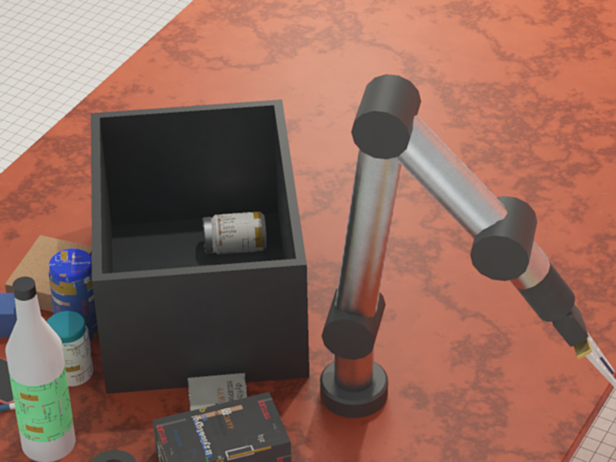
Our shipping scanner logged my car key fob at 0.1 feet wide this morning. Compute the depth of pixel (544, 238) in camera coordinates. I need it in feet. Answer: 9.5
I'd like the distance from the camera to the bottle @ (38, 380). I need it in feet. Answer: 8
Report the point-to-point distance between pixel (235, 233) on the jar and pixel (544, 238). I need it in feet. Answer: 1.6
